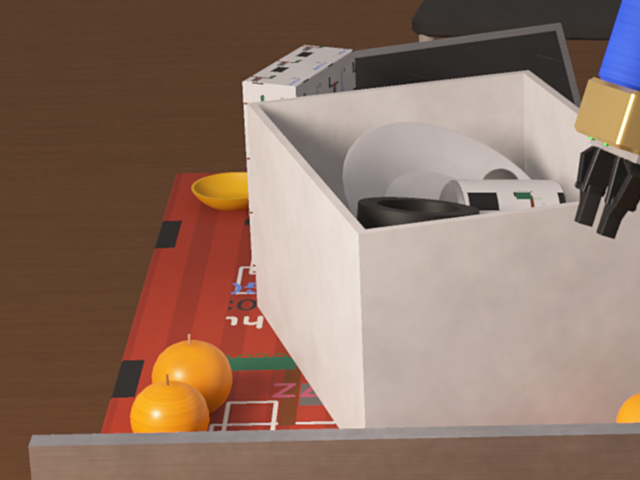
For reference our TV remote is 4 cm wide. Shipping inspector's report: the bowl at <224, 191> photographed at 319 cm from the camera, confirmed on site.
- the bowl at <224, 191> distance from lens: 319 cm.
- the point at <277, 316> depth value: 270 cm.
